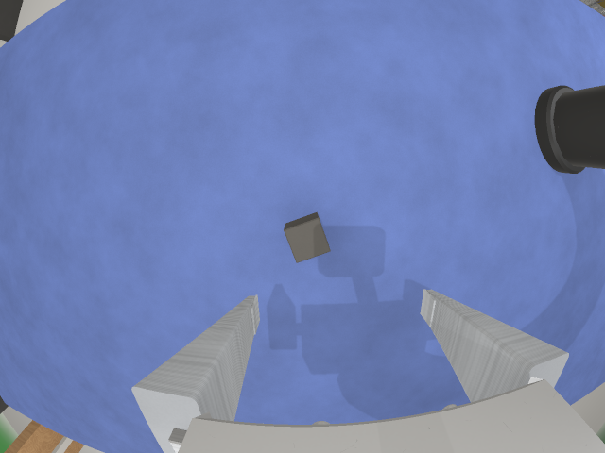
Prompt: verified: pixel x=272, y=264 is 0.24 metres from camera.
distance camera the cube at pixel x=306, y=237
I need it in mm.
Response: About 207 mm.

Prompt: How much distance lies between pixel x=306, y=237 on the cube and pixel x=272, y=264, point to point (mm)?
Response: About 50 mm.

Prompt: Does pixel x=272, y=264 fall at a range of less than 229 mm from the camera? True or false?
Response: False.

